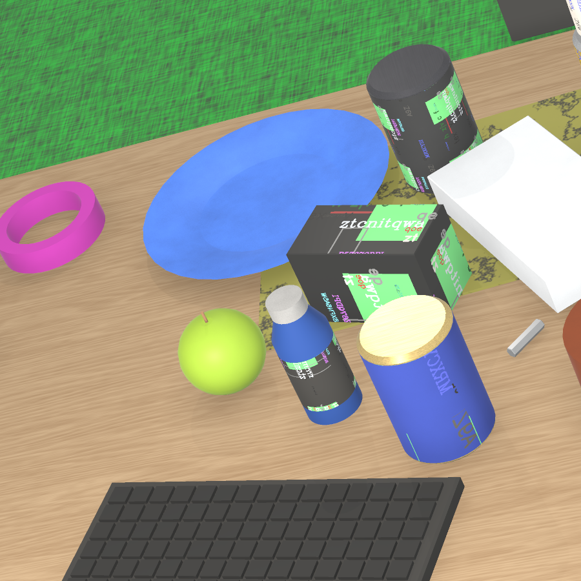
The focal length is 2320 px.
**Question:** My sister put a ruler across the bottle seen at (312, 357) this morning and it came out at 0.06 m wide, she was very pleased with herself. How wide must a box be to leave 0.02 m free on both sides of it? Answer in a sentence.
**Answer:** That comes to 0.1 m.

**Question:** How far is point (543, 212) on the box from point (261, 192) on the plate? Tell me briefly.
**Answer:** Straight line: 0.43 m.

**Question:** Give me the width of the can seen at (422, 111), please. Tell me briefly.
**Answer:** 0.1 m wide.

